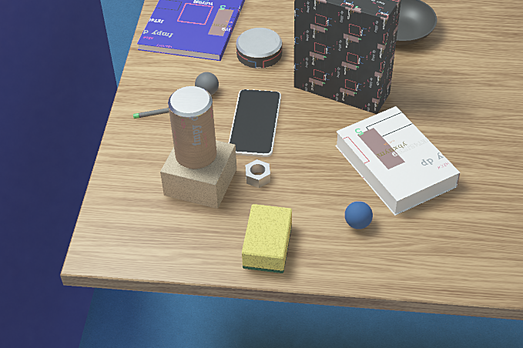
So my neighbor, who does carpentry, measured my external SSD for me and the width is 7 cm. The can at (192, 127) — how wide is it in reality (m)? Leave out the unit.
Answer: 0.06
